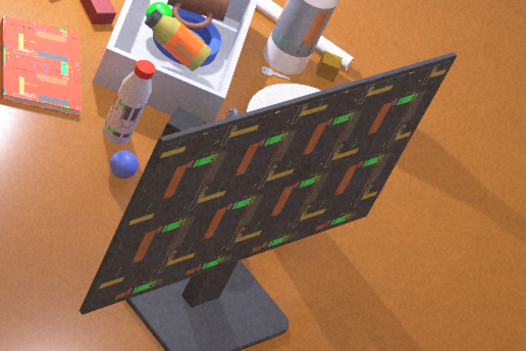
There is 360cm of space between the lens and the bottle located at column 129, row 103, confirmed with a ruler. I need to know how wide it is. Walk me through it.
Depth ≈ 360.0 cm (from the question)
Edge pixels: (116, 95), (144, 107)
Span in pixels = sqrt((144 - 116)^2 + (107 - 95)^2) = 30 px
Focal length ≈ 2340 px
True span = depth * span in pixels / focal length = 360.0 * 30 / 2340 = 4.6 cm
